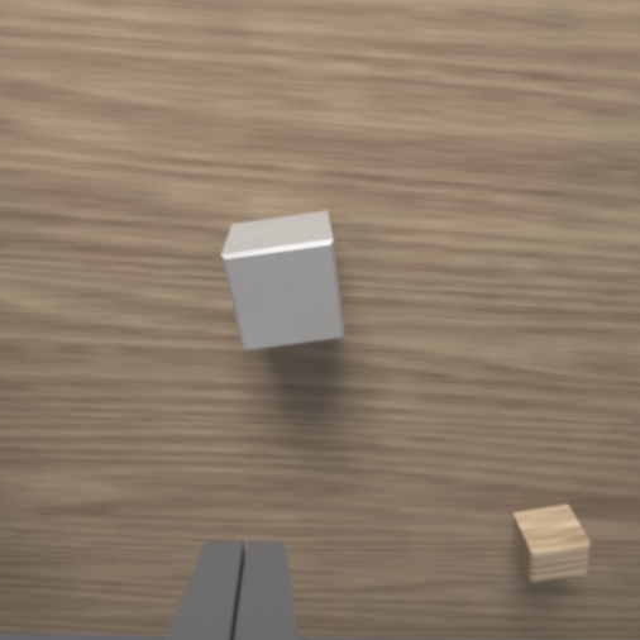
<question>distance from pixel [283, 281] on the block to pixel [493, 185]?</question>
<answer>roughly 98 mm</answer>
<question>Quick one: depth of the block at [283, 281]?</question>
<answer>roughly 191 mm</answer>
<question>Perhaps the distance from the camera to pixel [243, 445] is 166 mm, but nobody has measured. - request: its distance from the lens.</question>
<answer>roughly 275 mm</answer>
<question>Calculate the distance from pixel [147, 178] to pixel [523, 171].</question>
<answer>roughly 152 mm</answer>
